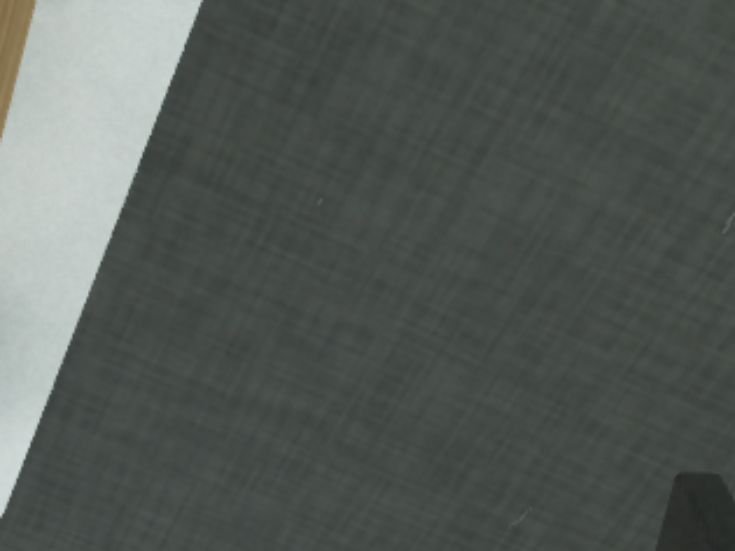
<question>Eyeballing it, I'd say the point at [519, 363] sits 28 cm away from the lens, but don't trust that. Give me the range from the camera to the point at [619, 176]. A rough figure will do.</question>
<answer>Around 20 cm</answer>
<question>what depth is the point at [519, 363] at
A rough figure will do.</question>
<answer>Around 21 cm</answer>
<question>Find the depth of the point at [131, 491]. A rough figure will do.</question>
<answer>Around 23 cm</answer>
